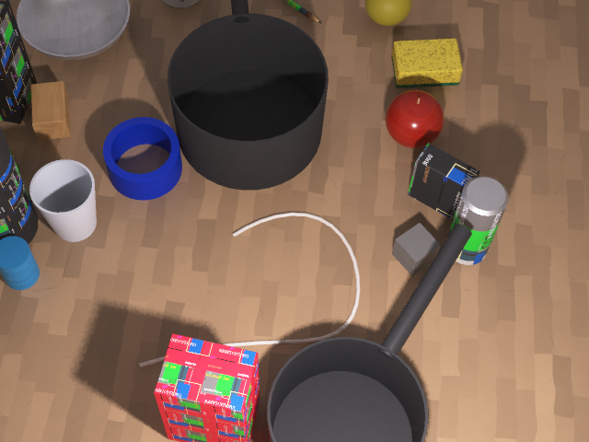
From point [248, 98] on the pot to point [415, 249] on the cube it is 32cm.
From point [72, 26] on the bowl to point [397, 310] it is 62cm.
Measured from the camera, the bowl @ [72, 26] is 141cm away.
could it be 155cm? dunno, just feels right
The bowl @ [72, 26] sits 141cm from the camera.
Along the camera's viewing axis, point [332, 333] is 119cm out.
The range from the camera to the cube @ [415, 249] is 121cm.
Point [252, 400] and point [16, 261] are 33cm apart.
